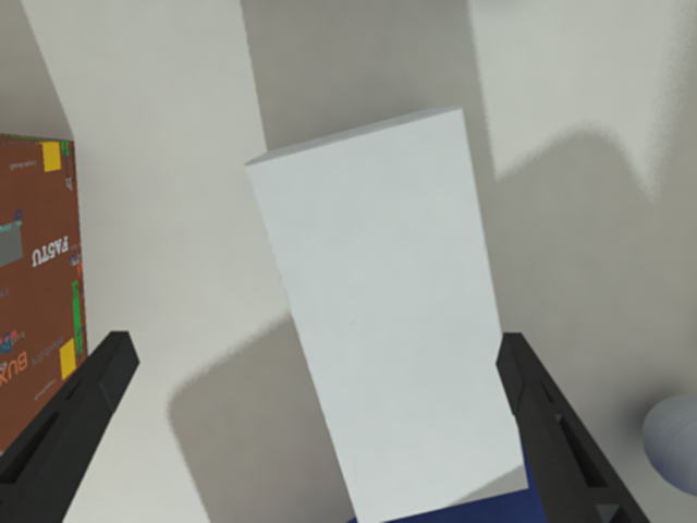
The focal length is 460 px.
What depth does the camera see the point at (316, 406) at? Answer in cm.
around 21.6 centimeters
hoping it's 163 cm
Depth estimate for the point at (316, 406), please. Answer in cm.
around 21.6 centimeters
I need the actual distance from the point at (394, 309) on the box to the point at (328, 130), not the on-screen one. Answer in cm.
around 7.7 centimeters
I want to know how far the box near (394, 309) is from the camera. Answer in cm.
around 14.7 centimeters
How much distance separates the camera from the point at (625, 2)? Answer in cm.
around 17 centimeters
